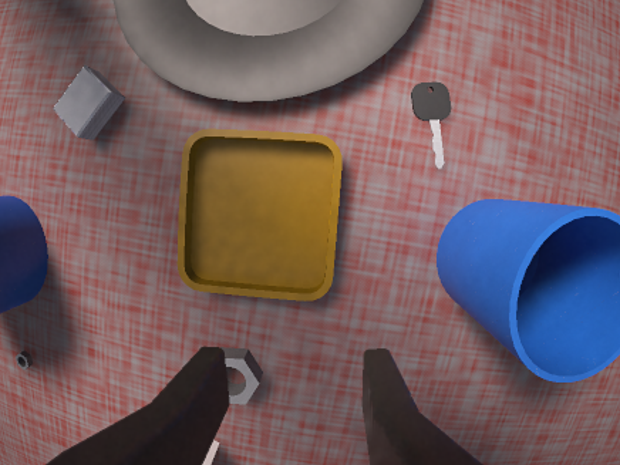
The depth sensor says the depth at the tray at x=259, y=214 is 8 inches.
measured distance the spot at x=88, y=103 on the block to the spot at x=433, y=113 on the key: 7 inches
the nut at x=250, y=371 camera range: 8 inches
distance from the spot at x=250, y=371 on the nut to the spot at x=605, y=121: 10 inches
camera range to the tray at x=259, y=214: 8 inches
